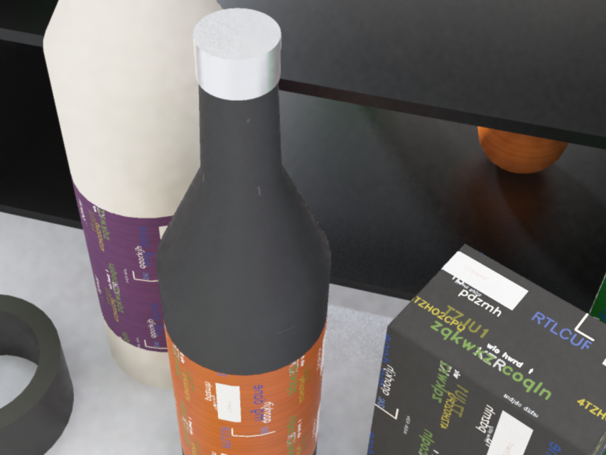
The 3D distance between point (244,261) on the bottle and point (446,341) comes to 9.9 cm.
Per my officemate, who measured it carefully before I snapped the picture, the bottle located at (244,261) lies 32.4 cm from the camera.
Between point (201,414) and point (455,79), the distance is 21.2 cm.
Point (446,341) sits 35.7 cm from the camera.
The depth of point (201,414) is 39 cm.
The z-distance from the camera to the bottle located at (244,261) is 32.4 cm.
